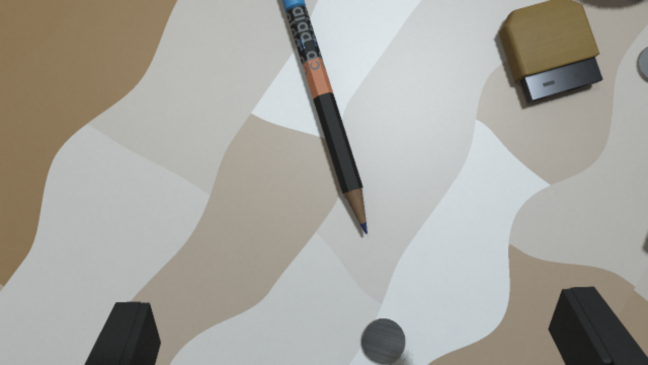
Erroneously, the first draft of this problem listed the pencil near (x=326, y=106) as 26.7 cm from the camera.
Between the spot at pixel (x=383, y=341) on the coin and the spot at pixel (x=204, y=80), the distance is 13.3 cm.
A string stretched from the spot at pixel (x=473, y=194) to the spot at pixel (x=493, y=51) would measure 6.5 cm.
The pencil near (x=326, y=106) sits 21.6 cm from the camera.
